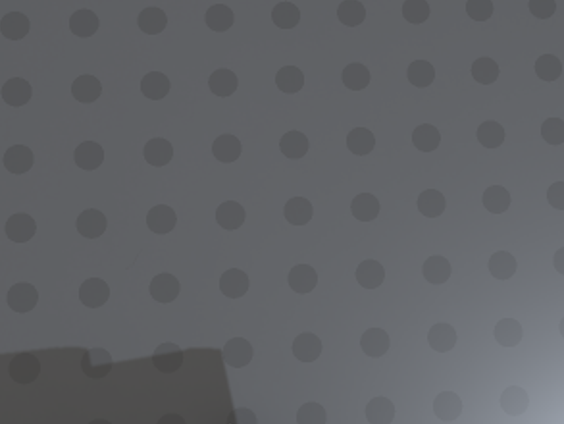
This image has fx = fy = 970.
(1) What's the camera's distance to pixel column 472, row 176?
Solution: 17.5 cm
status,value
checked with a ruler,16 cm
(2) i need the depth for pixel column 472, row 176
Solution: 16 cm
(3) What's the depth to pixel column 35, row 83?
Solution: 16.1 cm
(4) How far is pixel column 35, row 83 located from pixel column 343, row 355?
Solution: 6.6 cm
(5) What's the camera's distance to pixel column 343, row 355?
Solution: 15.6 cm
